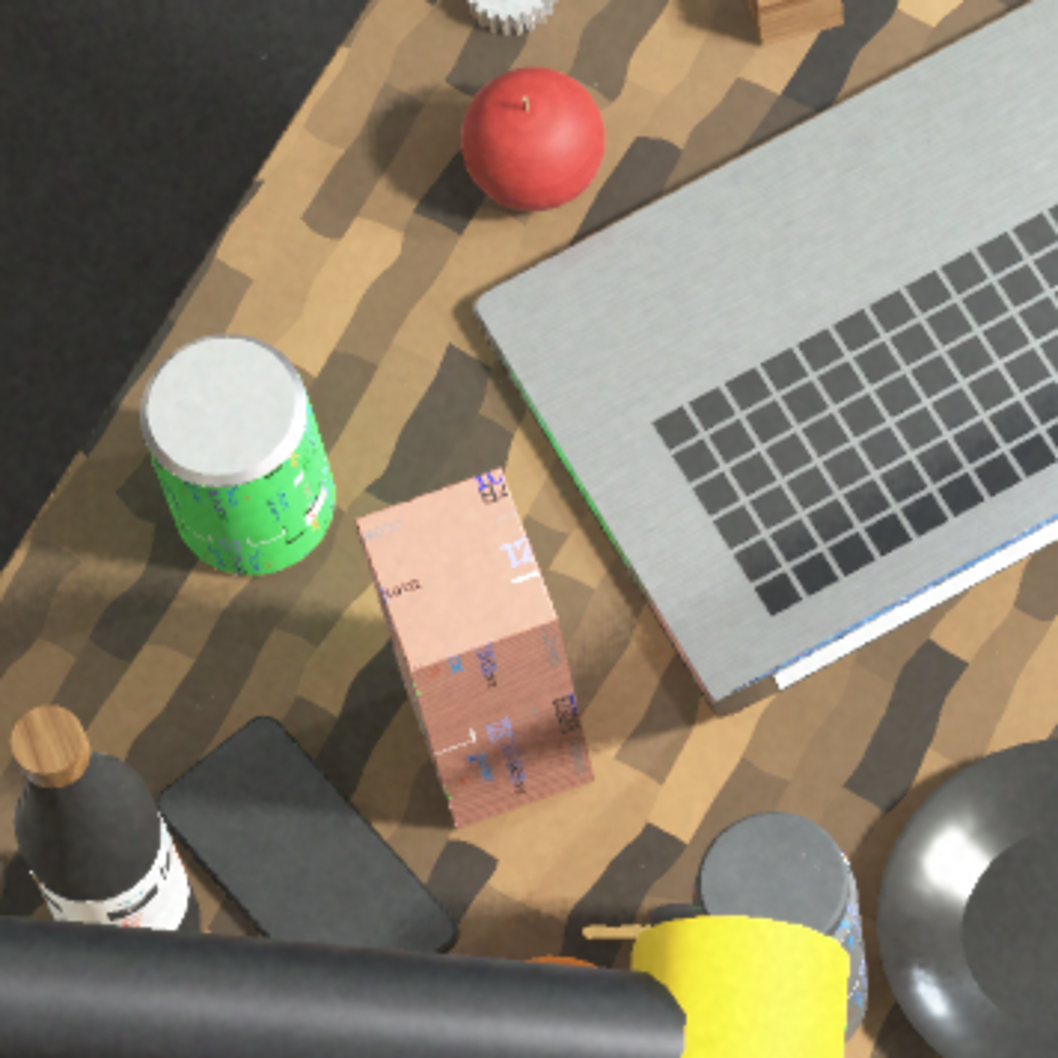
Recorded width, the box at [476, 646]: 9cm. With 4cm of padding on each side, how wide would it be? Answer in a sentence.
That comes to 17cm.
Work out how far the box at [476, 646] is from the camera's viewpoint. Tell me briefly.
324cm.
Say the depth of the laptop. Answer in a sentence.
That's 355cm.
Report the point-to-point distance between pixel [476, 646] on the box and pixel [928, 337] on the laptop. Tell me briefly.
Straight line: 45cm.
